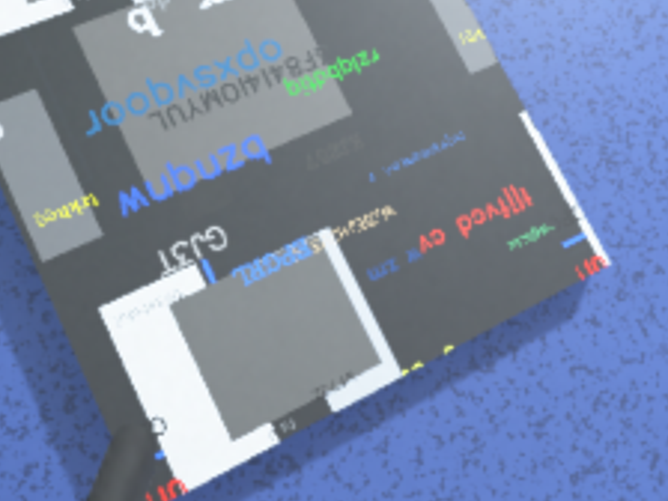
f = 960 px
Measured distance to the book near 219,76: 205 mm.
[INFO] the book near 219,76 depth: 205 mm
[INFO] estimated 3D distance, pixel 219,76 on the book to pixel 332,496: 91 mm
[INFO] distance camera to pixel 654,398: 218 mm
